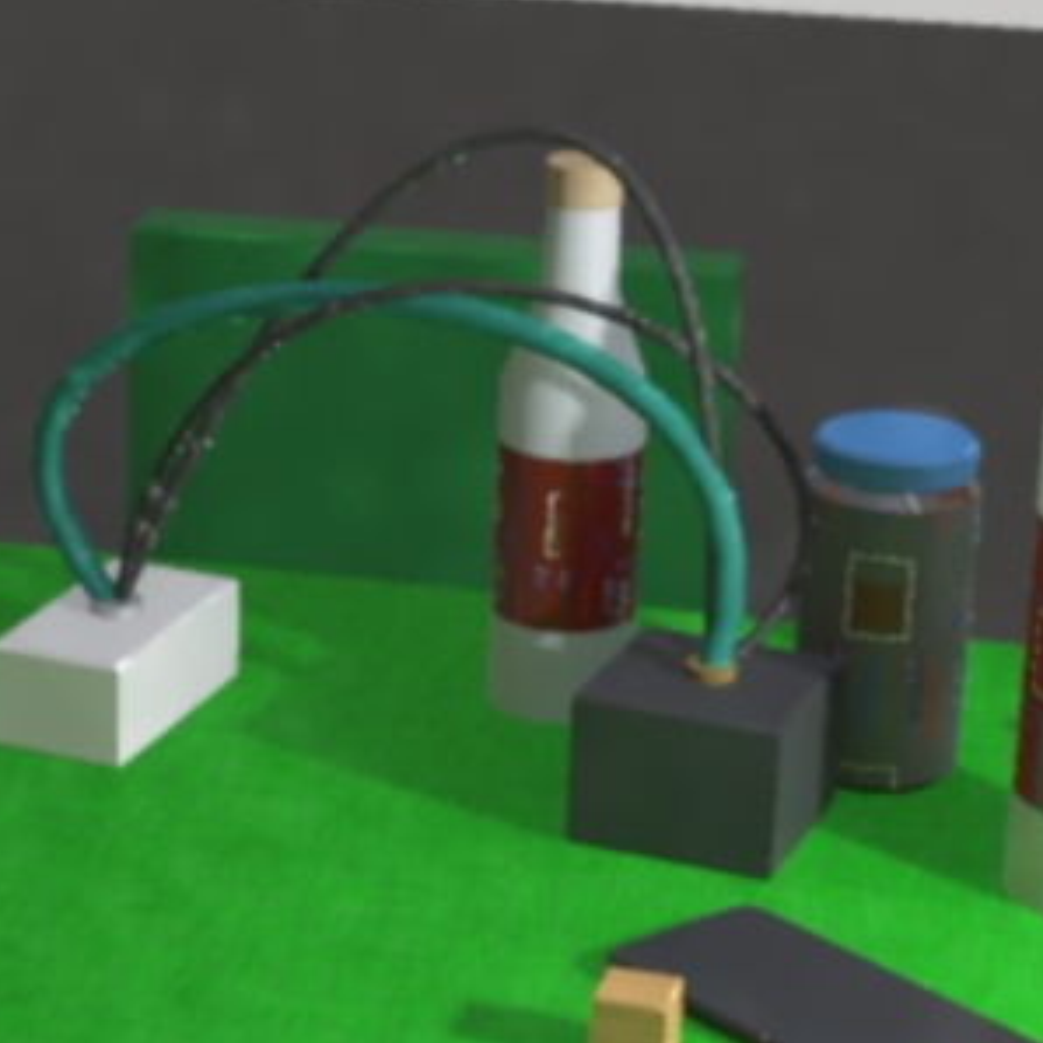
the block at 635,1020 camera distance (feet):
4.4
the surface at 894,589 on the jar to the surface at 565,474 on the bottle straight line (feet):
0.5
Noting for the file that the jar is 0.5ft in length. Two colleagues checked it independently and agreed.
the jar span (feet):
0.5
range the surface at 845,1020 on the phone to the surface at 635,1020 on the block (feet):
0.3
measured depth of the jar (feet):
5.1
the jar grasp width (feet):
0.2
